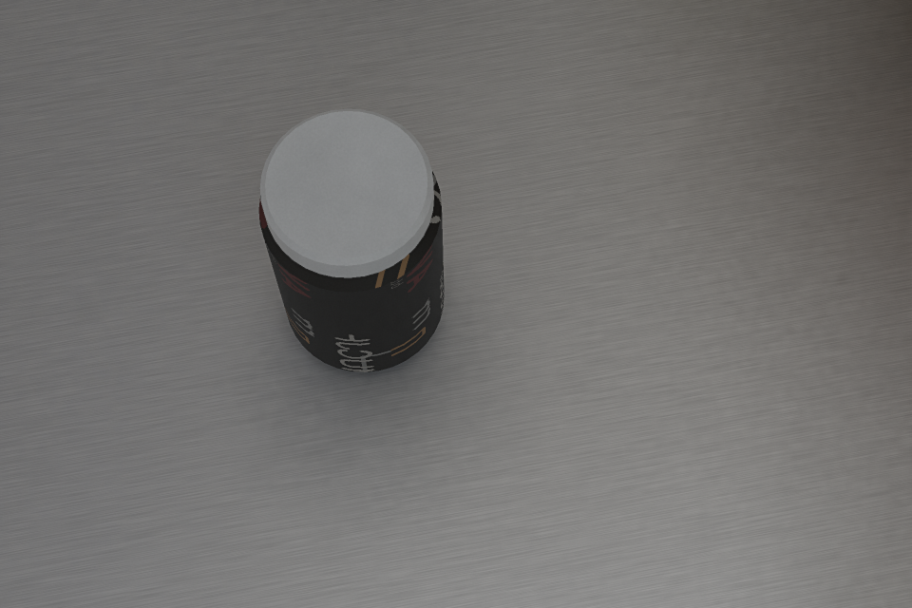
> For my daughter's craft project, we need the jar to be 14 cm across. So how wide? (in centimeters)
Approximately 6 cm.
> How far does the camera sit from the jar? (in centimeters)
Approximately 53 cm.
